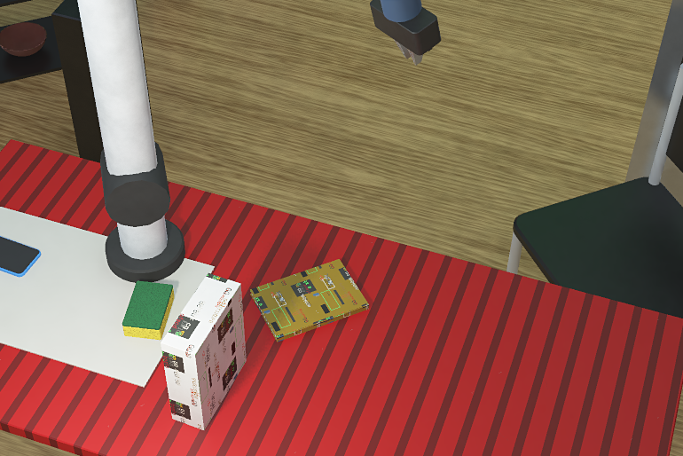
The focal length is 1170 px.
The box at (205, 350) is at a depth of 6 feet.
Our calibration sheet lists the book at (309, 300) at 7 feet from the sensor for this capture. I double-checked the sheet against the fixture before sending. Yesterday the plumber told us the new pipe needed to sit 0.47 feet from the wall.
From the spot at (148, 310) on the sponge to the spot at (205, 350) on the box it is 1 foot.
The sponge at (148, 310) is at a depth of 7 feet.
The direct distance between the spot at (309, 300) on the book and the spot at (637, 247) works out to 3 feet.
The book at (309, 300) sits 7 feet from the camera.
